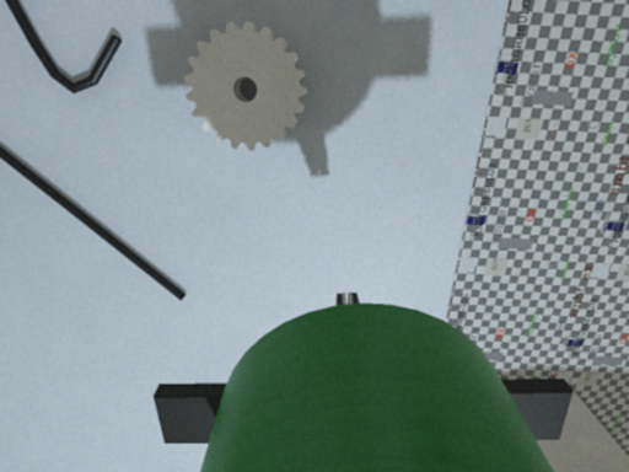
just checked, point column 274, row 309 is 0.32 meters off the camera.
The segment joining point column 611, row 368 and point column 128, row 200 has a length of 1.94 meters.
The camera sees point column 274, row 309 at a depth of 0.32 meters.
